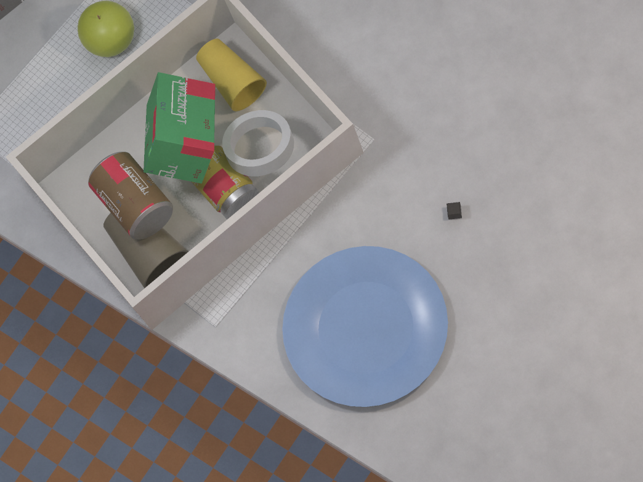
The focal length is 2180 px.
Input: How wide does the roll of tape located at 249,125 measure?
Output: 0.1 m
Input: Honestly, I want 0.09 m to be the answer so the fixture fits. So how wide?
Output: 0.1 m
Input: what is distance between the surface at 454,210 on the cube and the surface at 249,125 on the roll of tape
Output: 0.32 m
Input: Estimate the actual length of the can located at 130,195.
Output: 0.13 m
